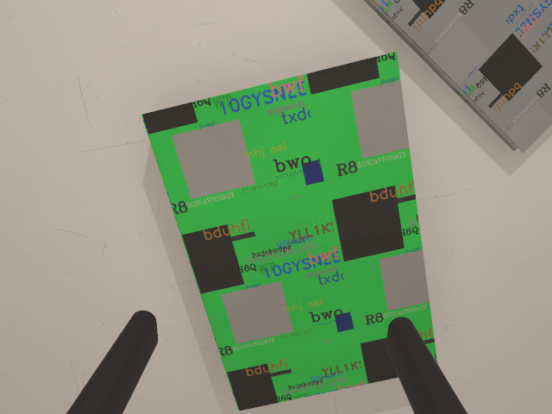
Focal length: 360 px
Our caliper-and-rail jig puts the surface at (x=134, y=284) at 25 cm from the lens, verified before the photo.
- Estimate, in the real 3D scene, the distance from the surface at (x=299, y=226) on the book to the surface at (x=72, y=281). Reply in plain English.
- I get 16.4 cm.
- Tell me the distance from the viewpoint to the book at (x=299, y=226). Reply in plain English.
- That's 21.3 cm.
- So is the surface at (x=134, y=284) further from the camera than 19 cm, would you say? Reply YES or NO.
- YES.
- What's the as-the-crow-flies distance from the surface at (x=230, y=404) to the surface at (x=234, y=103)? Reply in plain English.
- 22.9 cm
